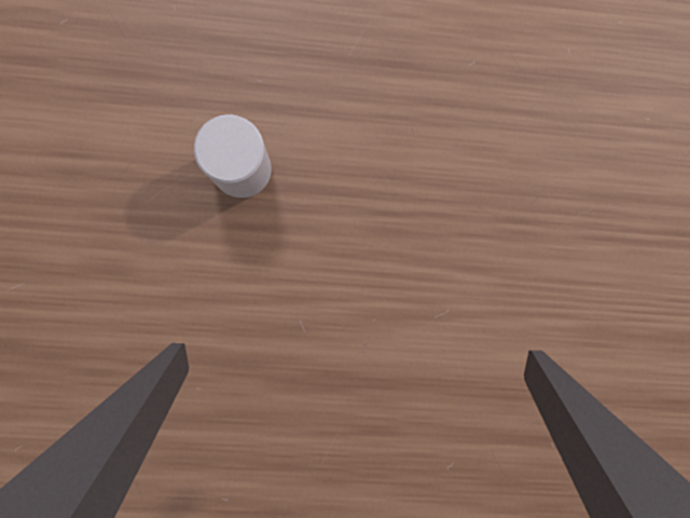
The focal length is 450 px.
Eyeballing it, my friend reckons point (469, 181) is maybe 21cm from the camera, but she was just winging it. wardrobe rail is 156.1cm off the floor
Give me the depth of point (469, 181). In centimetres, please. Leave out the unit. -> 23.9
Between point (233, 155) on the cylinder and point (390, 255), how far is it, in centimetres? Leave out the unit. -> 9.3
